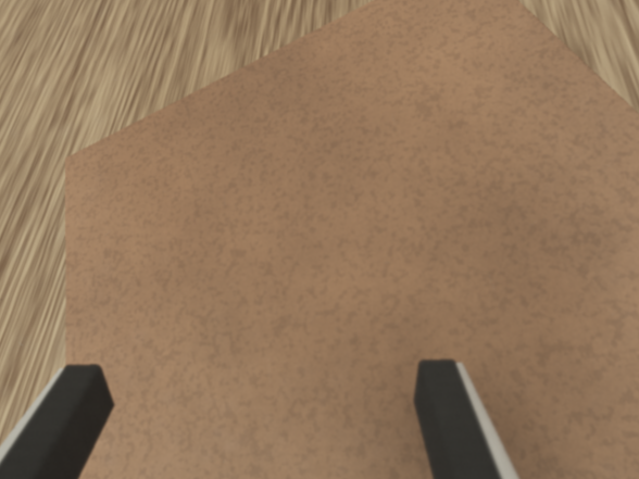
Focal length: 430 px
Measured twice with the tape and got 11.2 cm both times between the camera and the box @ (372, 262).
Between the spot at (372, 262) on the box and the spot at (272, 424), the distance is 4.6 cm.
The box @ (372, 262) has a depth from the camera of 11.2 cm.
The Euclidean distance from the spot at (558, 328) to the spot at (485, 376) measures 1.8 cm.
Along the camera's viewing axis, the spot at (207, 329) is 11.7 cm out.
